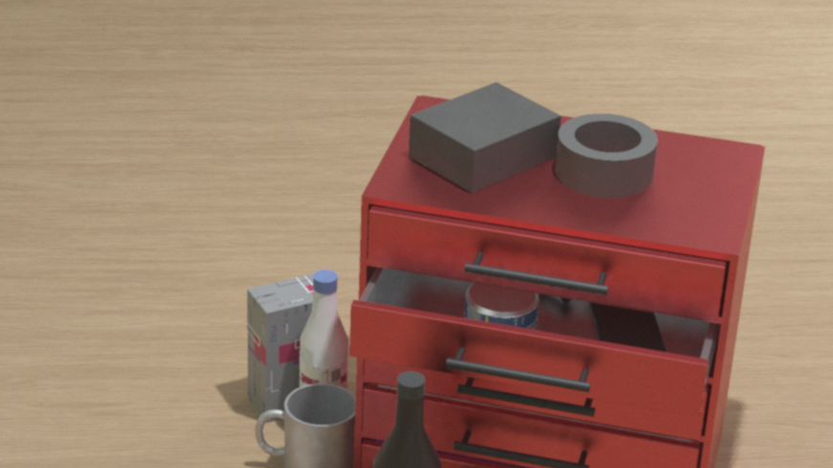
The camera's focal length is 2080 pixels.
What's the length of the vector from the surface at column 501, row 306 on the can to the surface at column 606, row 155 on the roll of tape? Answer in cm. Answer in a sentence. It comes to 21 cm.
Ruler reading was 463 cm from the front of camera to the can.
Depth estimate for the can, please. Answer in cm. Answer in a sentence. The depth is 463 cm.
